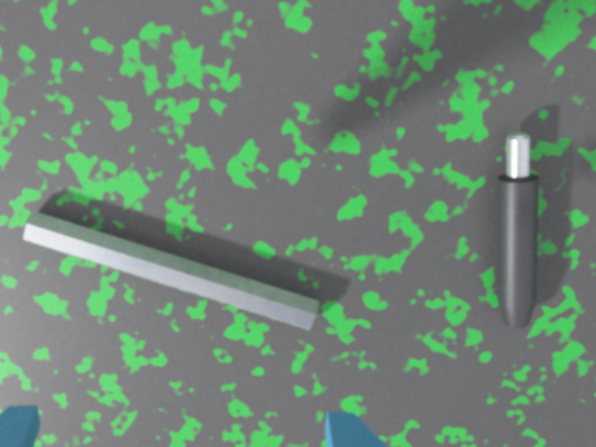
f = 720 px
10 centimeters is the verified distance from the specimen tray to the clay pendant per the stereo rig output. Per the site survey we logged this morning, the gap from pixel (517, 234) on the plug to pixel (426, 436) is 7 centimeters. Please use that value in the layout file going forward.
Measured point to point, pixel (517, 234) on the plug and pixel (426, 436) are 7 centimeters apart.
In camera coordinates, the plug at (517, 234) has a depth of 18 centimeters.
